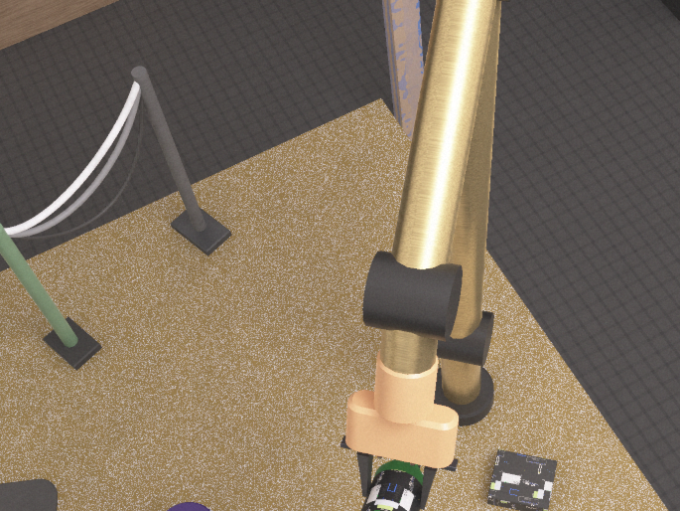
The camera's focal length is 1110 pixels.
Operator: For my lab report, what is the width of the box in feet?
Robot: 0.3
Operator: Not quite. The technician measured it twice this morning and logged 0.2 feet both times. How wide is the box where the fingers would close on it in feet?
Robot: 0.2
